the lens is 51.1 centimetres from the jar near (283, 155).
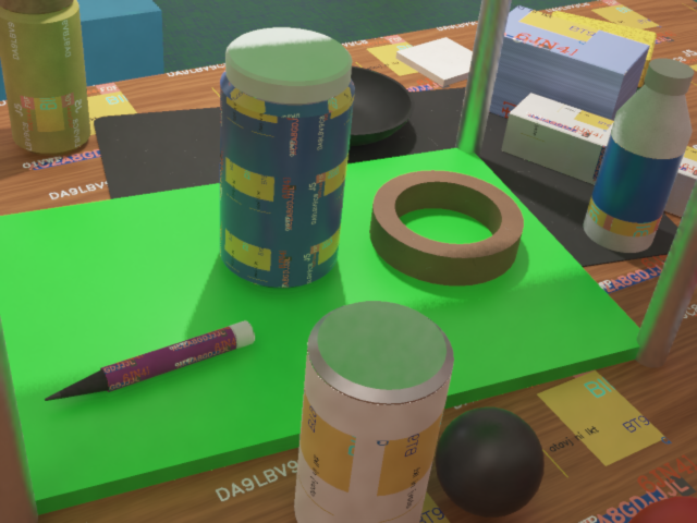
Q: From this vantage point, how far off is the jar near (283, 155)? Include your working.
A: Depth = 51.1 cm (your figure)
No estimate is needed, so the answer is 51.1 cm.
